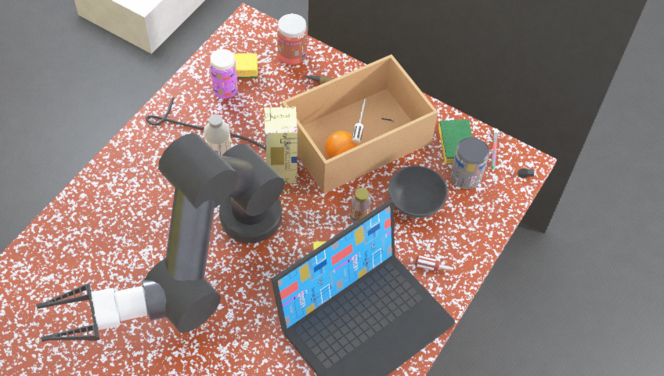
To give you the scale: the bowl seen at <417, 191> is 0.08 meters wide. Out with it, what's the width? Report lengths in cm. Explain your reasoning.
Physical size = 8.0 cm, as given
No estimate is needed, so the answer is 8.0 cm.
